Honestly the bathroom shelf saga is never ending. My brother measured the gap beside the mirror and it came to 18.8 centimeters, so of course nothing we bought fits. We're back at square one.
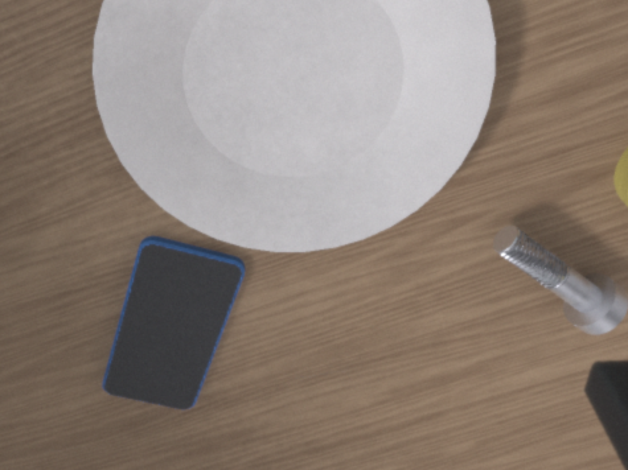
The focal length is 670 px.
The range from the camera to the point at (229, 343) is 47.8 centimeters.
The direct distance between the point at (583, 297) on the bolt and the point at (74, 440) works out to 38.9 centimeters.
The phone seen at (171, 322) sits 45.3 centimeters from the camera.
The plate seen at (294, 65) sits 36.2 centimeters from the camera.
